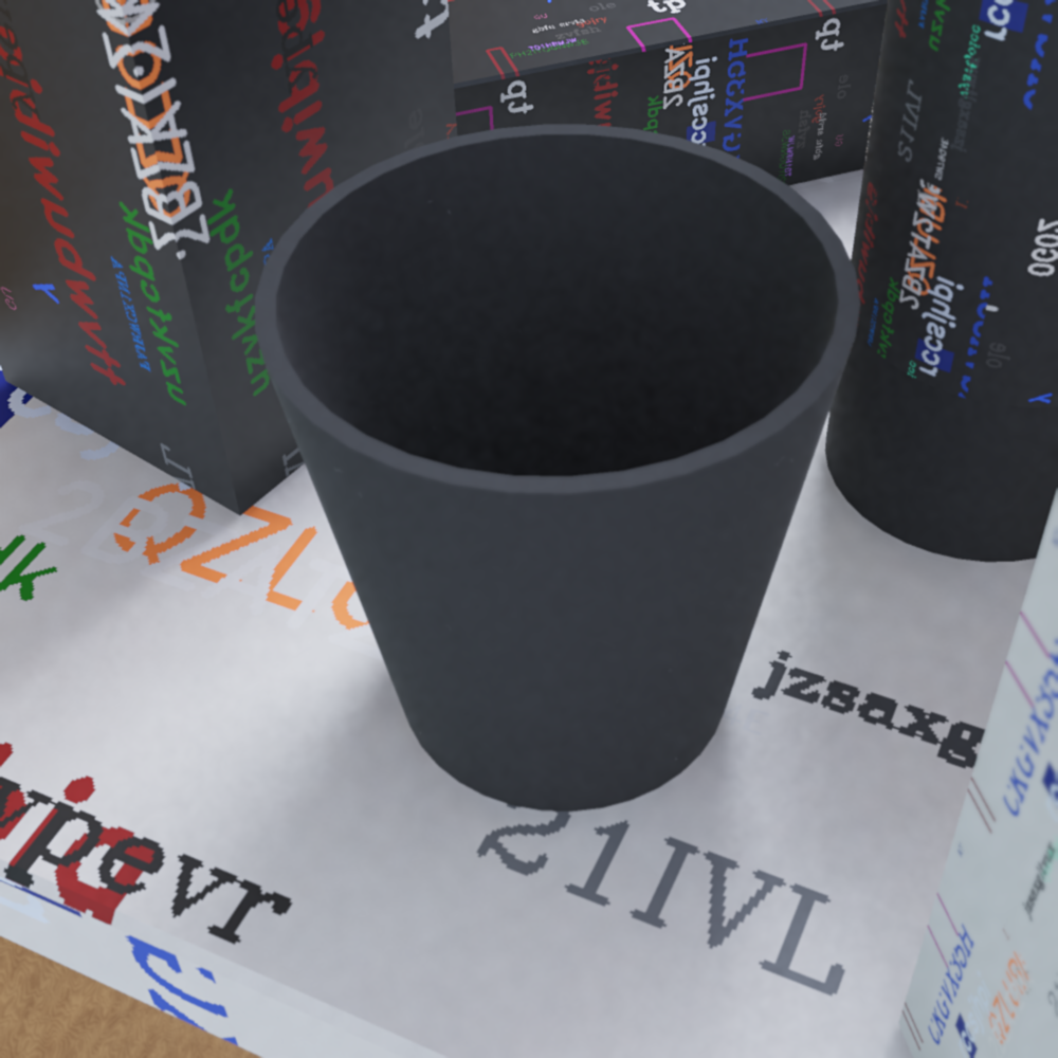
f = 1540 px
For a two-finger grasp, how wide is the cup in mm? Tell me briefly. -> Measured across, the cup comes to 81 millimetres.
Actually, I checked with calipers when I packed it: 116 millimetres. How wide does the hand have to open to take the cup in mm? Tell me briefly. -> Measured across, the cup comes to 116 millimetres.
